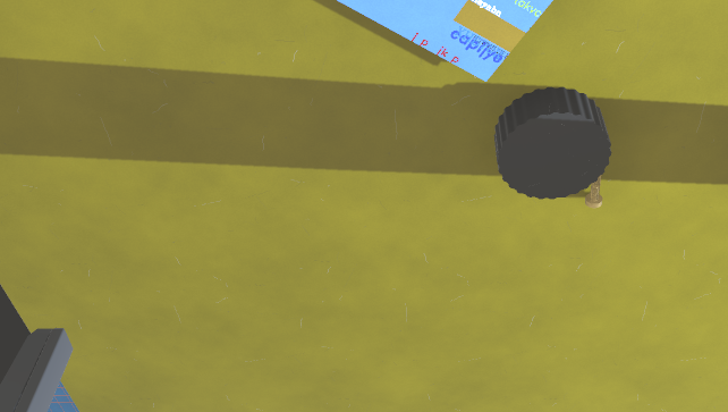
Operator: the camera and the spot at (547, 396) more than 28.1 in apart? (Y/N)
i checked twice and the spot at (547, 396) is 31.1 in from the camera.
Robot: Y.
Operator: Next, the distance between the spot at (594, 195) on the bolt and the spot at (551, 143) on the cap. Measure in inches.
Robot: 3.3 in.
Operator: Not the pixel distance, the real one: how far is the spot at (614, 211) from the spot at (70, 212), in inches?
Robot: 17.8 in.
